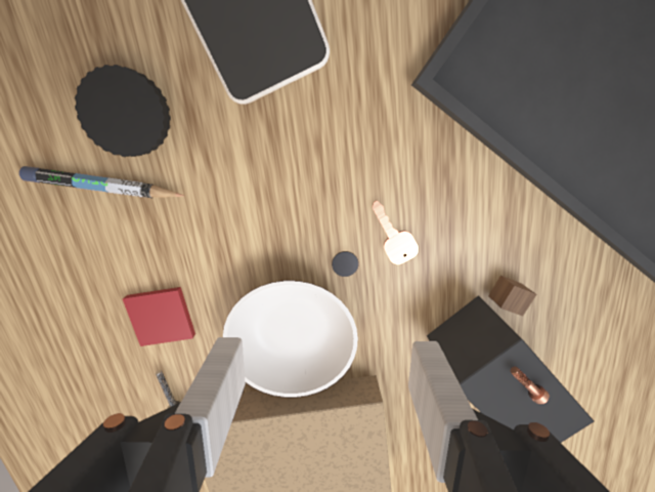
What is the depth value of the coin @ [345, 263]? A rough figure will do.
28 cm
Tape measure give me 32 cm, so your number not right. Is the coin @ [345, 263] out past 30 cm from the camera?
yes
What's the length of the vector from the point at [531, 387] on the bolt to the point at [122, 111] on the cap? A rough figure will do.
39 cm
